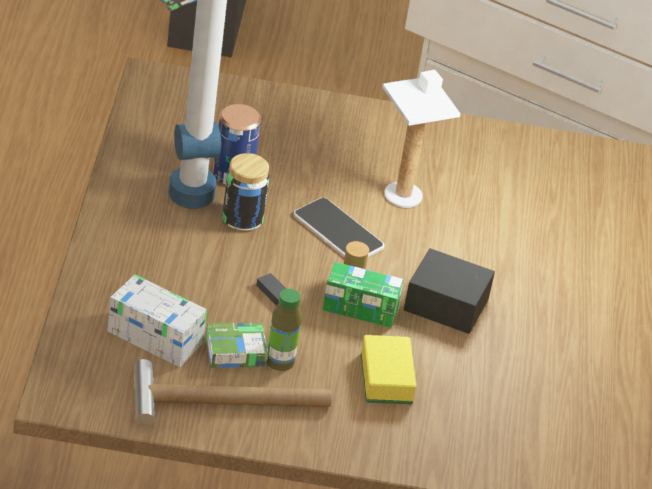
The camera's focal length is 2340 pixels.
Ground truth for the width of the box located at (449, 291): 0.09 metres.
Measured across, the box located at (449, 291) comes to 0.09 metres.
